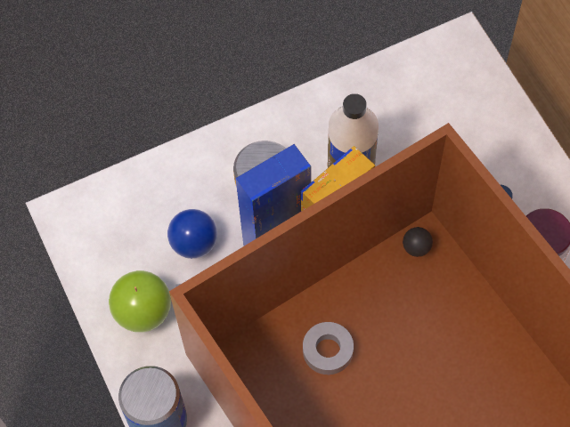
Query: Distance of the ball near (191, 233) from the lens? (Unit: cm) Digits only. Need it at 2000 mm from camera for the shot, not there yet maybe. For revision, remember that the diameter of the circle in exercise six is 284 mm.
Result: 169
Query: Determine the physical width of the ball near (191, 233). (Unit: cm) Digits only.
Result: 6
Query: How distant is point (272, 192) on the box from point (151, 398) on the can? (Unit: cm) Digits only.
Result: 29
